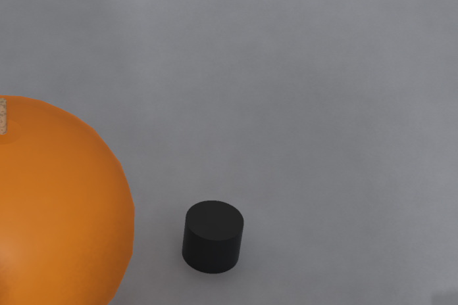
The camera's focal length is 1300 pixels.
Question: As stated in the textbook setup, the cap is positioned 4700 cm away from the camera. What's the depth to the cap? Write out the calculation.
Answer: 4700 cm can't be right, so I'll go by the picture.
Physical span ≈ 1.7 cm
Edges: (183, 233), (241, 240)
Span in pixels = √((241 - 183)² + (240 - 233)²) = 58 px
Depth = focal length · physical span / span in pixels = 1300 · 1.7 / 58 = 38.1 cm
